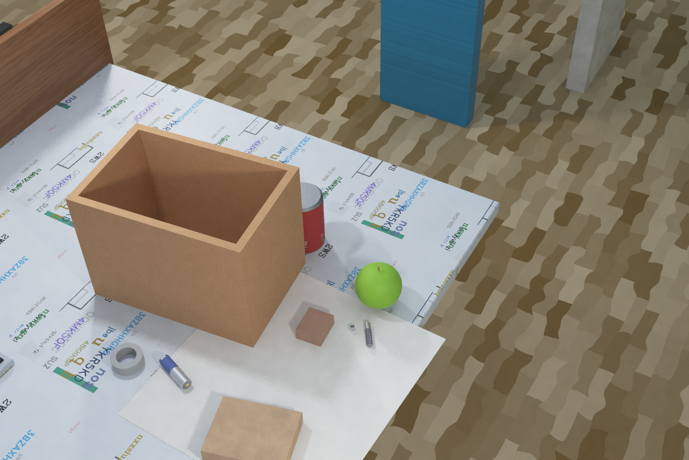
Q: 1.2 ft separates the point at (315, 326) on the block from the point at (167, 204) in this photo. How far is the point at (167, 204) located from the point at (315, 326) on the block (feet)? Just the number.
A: 1.2
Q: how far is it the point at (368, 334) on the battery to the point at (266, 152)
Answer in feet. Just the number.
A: 1.7
